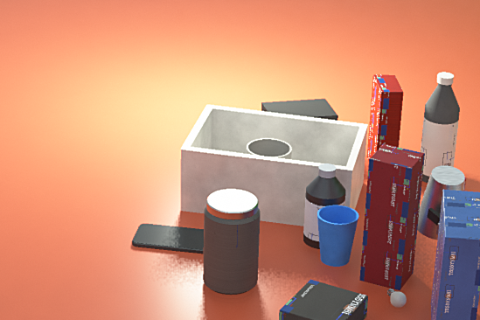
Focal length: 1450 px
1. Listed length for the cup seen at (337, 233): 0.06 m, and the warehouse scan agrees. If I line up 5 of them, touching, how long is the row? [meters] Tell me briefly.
It works out to 0.3 m.
